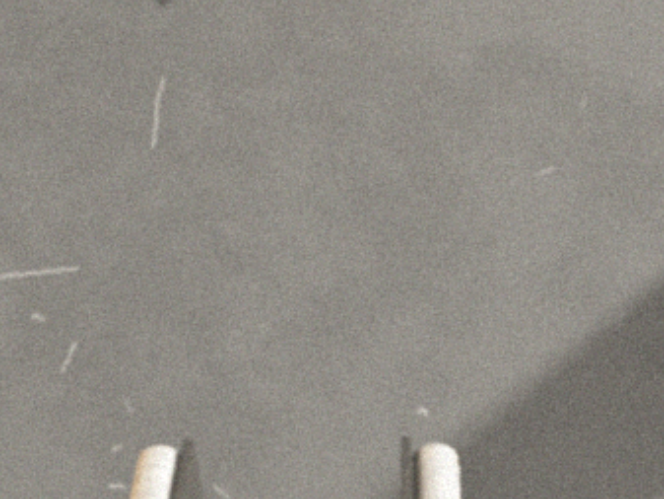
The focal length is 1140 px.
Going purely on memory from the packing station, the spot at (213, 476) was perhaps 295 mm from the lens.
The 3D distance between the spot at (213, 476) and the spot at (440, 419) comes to 77 mm.
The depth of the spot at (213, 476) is 381 mm.
